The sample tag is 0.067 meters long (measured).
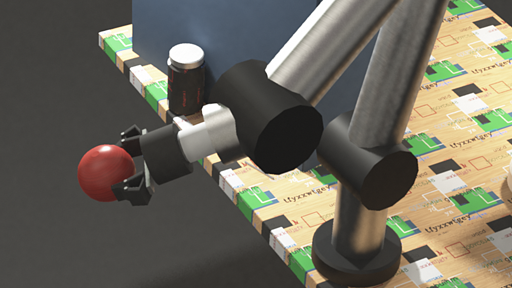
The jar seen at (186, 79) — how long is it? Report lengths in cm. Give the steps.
Distance from the camera ≈ 275.4 cm
Opposite edges: (185, 114), (186, 43)
Size in the image = √((186 - 185)² + (114 - 43)²) = 71 px
Focal length ≈ 1640 px
Real size = distance from the camera × size in the image / focal length = 275.4 × 71 / 1640 = 11.9 cm
